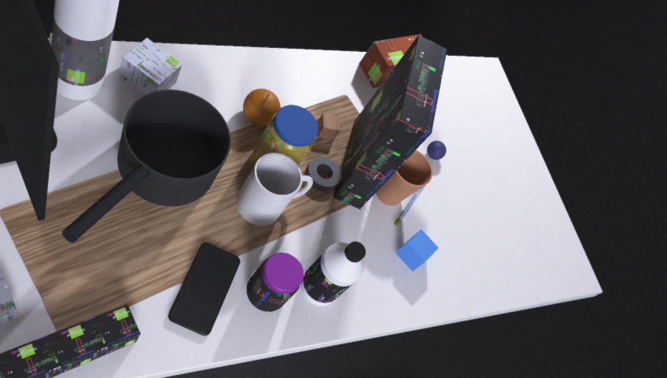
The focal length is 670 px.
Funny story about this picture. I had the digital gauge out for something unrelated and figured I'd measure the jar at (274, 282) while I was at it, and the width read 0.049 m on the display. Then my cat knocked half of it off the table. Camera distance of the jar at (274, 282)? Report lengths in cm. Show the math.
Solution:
Physical size ≈ 4.9 cm (your figure)
Edges: (259, 266), (290, 297)
Size in the image = √((290 − 259)² + (297 − 266)²) = 44 px
Distance = focal length × physical size ÷ size in the image = 670 × 4.9 ÷ 44 = 74.6 cm
